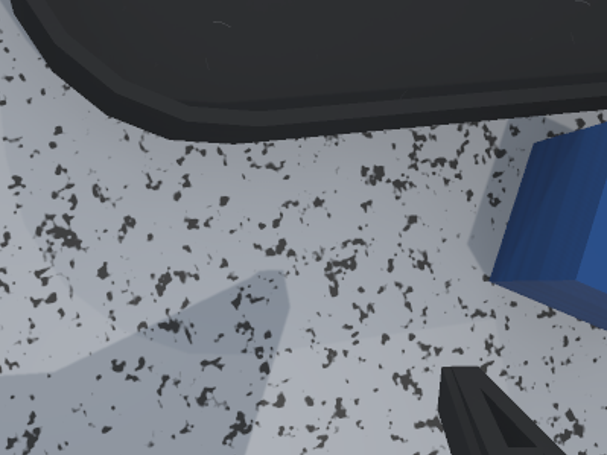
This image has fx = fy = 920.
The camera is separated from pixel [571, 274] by 16.7 centimeters.
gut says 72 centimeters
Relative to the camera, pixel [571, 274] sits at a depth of 16.7 centimeters.
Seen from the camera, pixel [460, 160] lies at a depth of 19.5 centimeters.
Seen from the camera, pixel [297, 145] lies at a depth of 18.5 centimeters.
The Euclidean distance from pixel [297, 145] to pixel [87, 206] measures 4.3 centimeters.
